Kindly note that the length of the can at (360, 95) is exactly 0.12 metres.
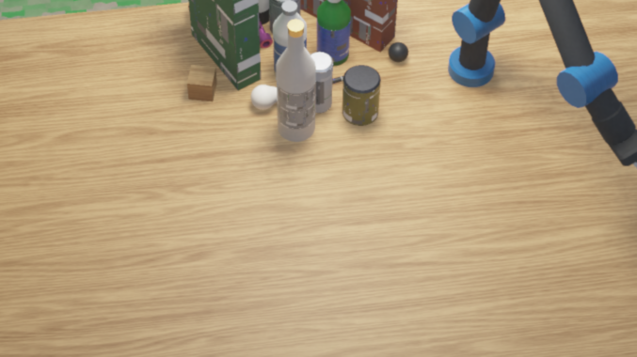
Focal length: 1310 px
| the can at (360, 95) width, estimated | 0.07 metres |
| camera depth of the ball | 2.64 metres |
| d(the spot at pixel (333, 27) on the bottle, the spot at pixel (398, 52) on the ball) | 0.15 metres |
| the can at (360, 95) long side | 0.12 metres |
